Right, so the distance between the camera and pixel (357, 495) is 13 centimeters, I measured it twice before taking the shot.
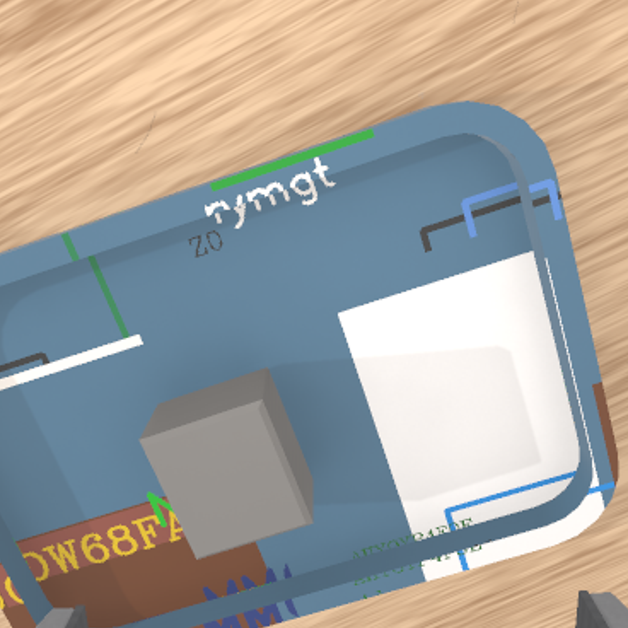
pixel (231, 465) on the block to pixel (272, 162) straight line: 5 centimeters
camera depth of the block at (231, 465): 11 centimeters
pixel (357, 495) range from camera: 13 centimeters
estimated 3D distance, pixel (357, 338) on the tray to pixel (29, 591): 8.3 centimeters
